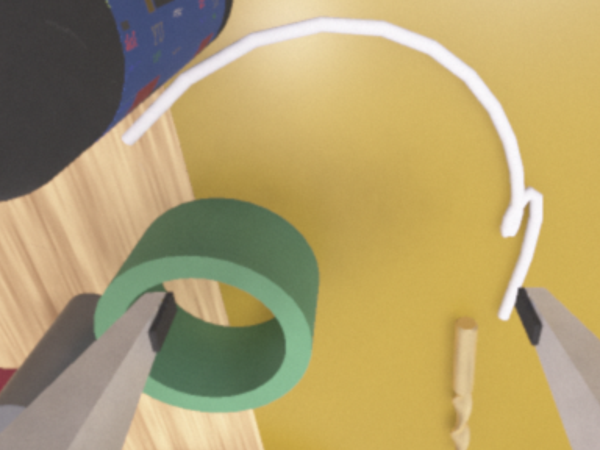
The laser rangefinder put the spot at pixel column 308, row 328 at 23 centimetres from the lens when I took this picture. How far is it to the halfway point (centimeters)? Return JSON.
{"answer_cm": 11.5}

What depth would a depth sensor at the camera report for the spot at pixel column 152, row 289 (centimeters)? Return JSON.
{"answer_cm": 27.5}

